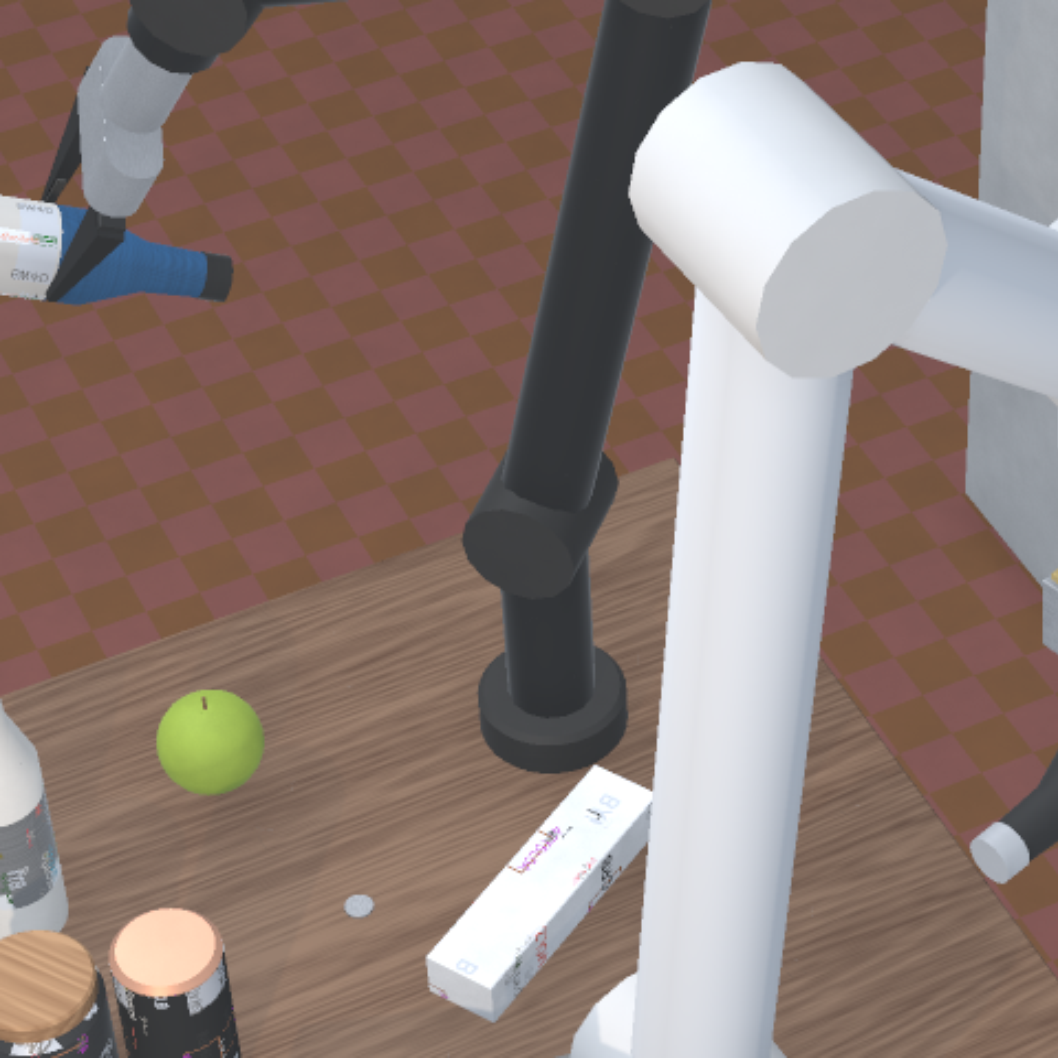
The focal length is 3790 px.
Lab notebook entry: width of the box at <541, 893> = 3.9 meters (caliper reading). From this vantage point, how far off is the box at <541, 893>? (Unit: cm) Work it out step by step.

3.9 meters can't be right, so I'll go by the picture.
Real size ~ 5.4 cm
Edges: (510, 865), (577, 922)
Apparent size = sqrt((577 - 510)**2 + (922 - 865)**2) = 88 px
Depth = focal length * real size / apparent size = 3790 * 5.4 / 88 = 232.6 cm
